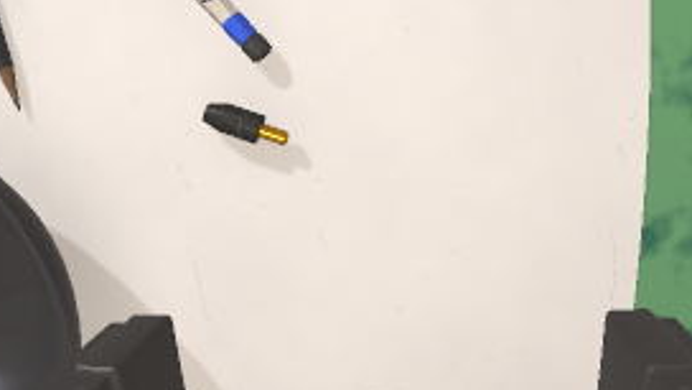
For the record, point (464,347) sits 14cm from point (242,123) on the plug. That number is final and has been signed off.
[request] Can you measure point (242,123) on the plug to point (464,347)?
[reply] 14cm
